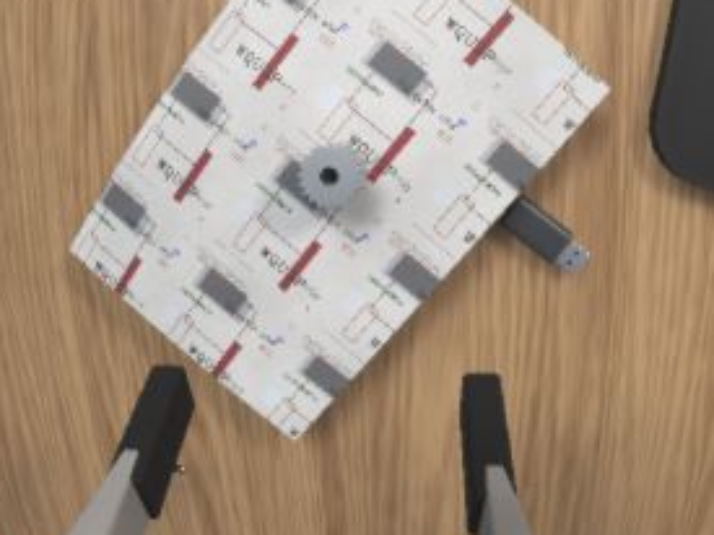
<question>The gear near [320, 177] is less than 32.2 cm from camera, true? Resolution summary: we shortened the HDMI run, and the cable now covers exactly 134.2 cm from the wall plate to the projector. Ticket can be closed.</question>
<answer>yep</answer>
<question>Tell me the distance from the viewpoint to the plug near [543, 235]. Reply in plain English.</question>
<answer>The camera is separated from the plug near [543, 235] by 25.6 cm.</answer>
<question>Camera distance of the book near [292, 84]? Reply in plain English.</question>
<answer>The book near [292, 84] sits 24.2 cm from the camera.</answer>
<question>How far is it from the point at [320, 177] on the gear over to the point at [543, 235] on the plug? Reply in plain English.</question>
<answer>As the crow flies, the point at [320, 177] on the gear to the point at [543, 235] on the plug is 9.9 cm.</answer>
